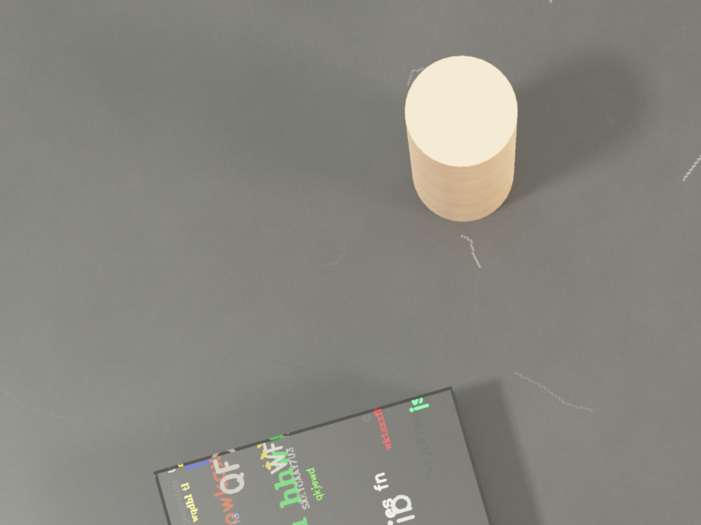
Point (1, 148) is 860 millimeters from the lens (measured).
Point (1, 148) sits 860 millimeters from the camera.
